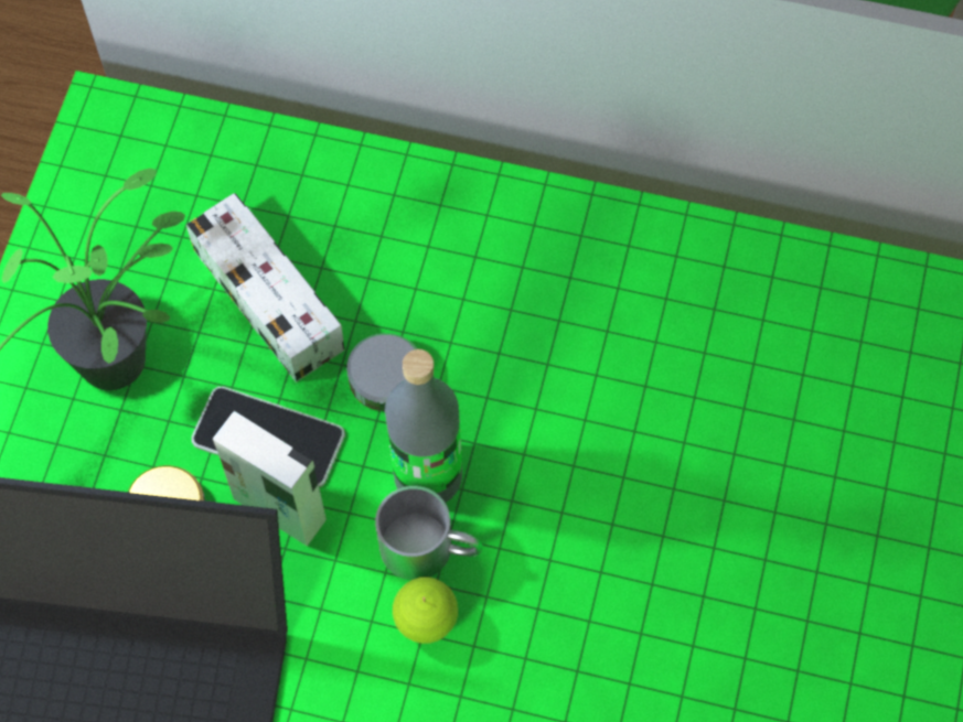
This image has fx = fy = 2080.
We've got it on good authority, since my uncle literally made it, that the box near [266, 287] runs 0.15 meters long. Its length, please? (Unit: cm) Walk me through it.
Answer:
True span = 15.0 cm, as given
So the length is 15.0 cm.
